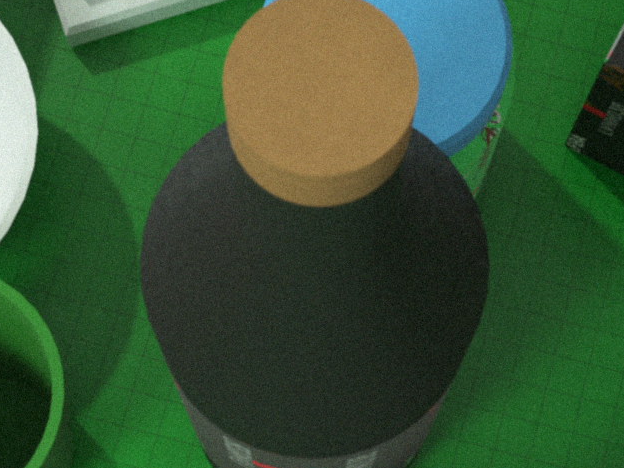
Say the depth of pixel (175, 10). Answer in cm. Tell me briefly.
Depth: 58.3 cm.
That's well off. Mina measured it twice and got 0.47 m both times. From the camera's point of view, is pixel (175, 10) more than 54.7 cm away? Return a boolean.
False
